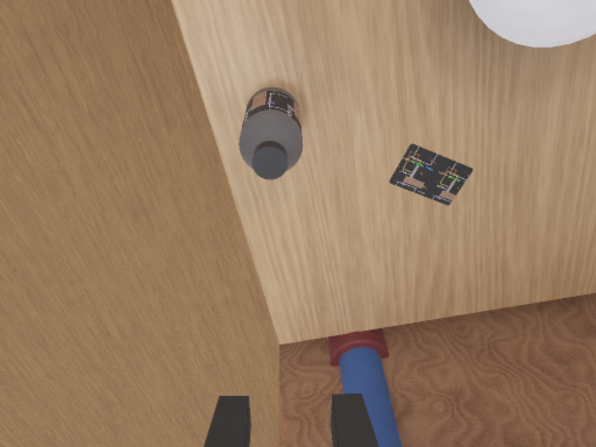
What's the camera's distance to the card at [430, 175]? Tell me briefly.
The card at [430, 175] has a depth from the camera of 52 cm.
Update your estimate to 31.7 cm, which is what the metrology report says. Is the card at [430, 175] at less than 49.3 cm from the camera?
yep
